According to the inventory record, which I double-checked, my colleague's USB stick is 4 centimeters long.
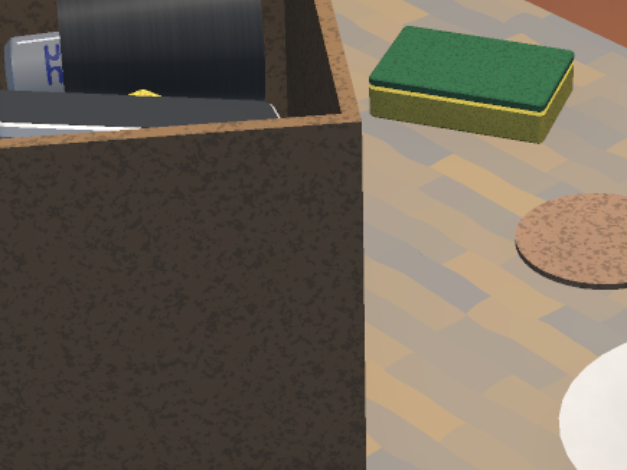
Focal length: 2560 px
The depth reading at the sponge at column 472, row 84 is 157 centimeters.
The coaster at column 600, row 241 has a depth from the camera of 146 centimeters.
